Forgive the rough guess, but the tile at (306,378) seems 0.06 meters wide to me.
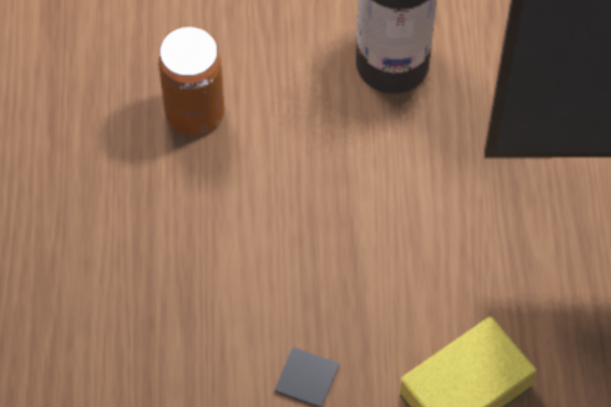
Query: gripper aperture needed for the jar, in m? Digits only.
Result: 0.06
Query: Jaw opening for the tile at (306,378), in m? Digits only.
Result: 0.05
